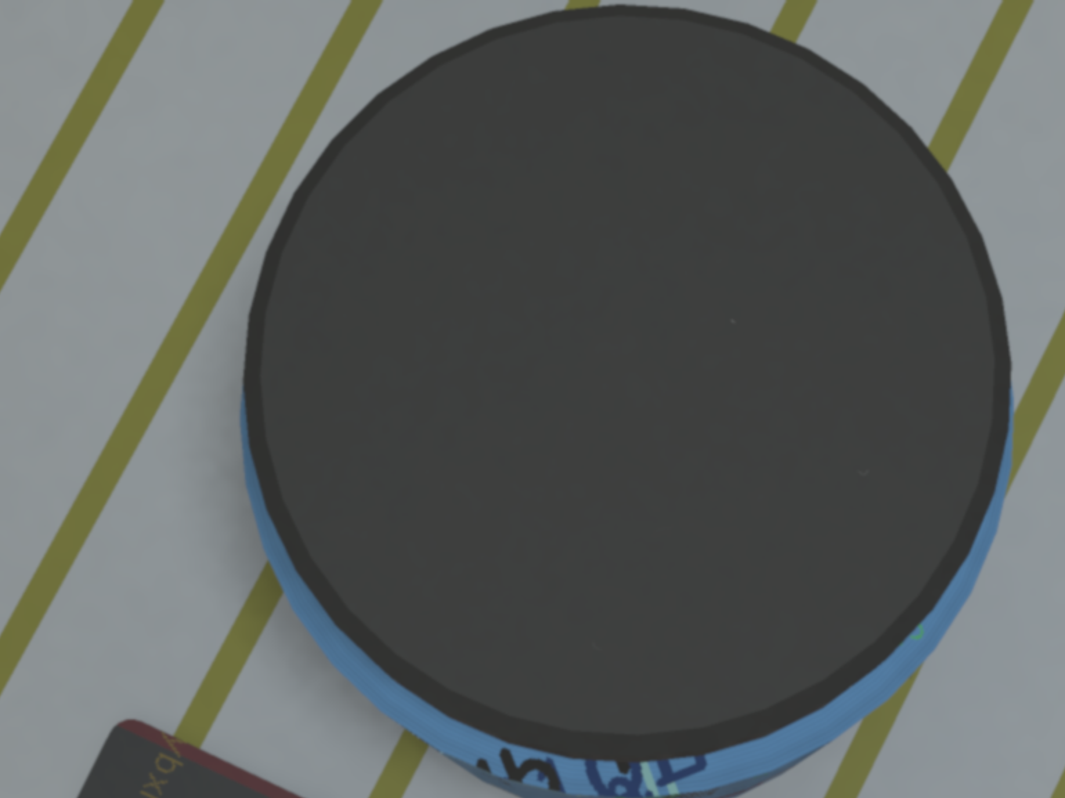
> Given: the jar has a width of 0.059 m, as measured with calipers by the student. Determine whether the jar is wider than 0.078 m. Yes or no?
no
